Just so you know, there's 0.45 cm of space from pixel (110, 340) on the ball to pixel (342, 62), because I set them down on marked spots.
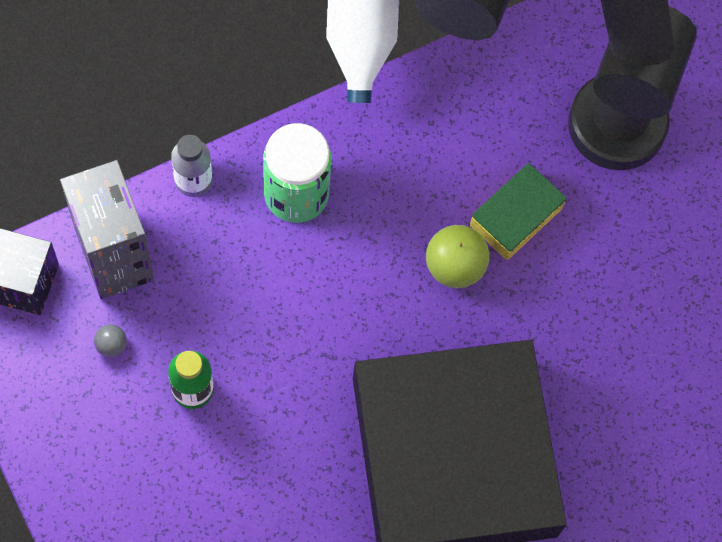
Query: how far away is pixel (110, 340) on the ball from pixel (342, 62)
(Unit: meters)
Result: Roughly 0.45 meters. The 0.45 cm figure must have the wrong number or unit.
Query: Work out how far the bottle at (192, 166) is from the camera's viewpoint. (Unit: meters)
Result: 2.13 meters.
